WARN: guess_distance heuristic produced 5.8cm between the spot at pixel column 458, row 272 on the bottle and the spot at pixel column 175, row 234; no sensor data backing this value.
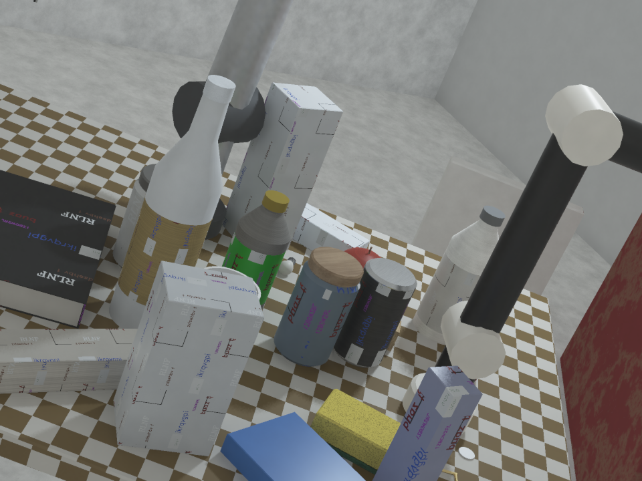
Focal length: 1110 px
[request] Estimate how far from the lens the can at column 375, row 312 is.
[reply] 129.8cm
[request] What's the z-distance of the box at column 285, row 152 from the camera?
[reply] 141.9cm
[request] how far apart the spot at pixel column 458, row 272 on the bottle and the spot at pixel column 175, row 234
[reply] 40.9cm
